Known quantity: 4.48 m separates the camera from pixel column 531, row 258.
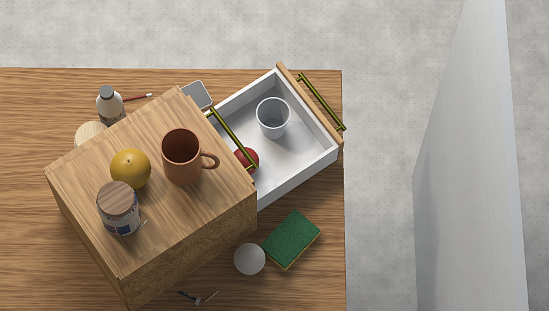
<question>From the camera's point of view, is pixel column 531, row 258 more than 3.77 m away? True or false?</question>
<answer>true</answer>
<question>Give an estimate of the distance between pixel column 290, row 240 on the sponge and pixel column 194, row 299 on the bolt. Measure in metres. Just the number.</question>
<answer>0.32</answer>
